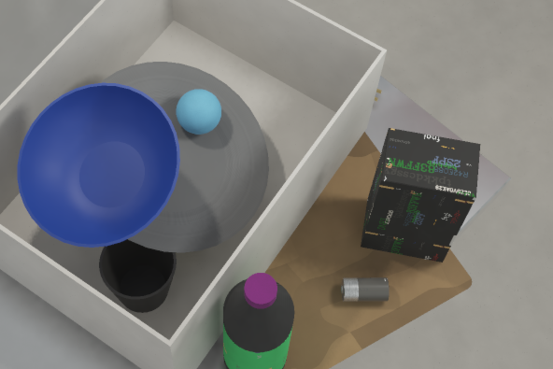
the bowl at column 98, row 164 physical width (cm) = 16.6
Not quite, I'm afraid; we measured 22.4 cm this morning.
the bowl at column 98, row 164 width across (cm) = 22.4
